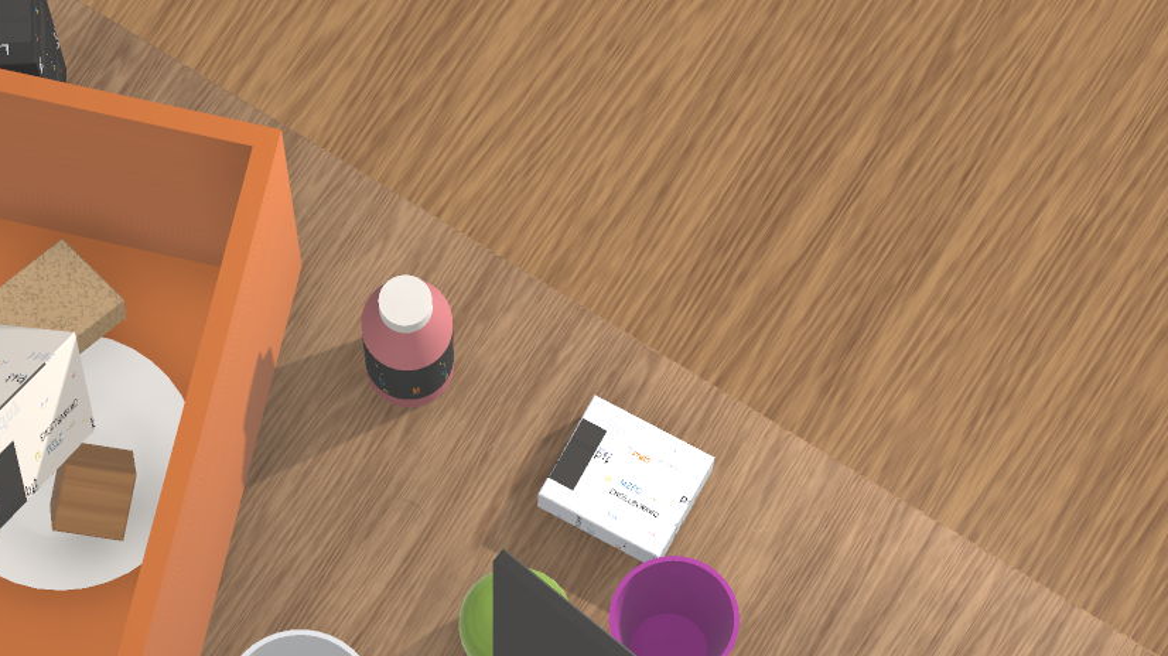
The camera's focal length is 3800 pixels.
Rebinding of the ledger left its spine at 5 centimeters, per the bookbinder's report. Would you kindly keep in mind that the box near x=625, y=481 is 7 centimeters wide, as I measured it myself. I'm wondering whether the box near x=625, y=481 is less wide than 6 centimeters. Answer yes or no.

no

